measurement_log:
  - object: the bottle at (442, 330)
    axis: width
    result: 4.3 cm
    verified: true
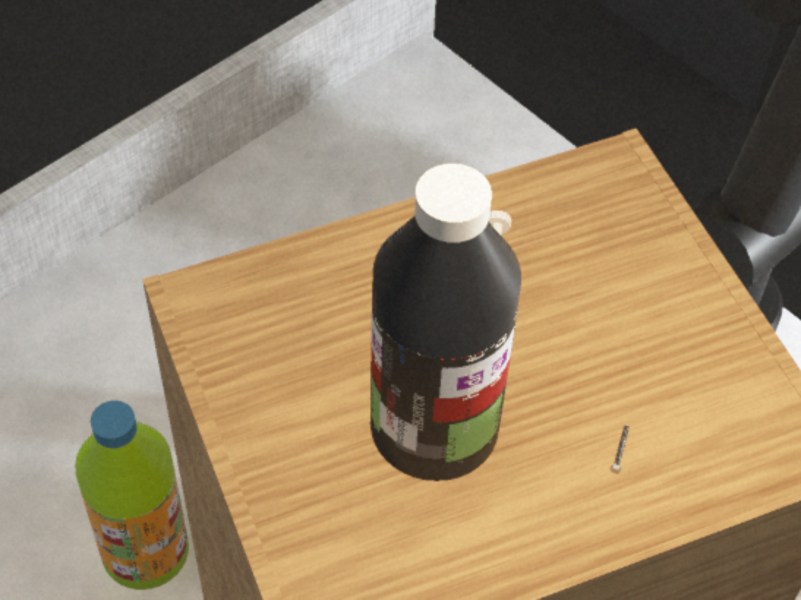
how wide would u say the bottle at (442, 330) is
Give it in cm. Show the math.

True size: about 4.3 cm (as stated)
Answer: 4.3 cm
